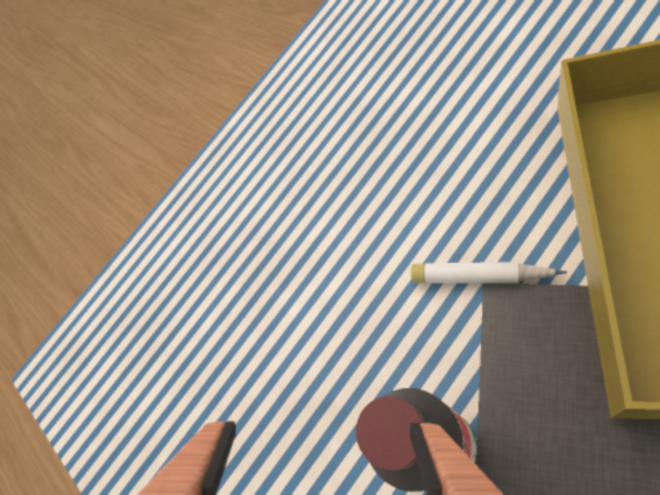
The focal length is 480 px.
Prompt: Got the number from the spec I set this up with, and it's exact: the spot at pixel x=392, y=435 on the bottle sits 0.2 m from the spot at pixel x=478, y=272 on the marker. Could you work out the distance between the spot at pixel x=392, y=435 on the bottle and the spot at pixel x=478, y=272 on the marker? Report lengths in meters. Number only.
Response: 0.2

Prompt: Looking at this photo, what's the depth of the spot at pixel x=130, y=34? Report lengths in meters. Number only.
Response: 2.34

